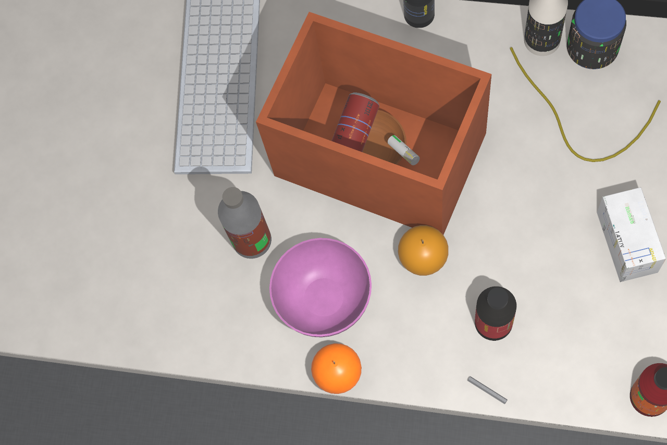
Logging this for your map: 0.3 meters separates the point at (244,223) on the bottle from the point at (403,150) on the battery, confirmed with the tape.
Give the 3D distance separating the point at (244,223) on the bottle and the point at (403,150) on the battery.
0.3 meters
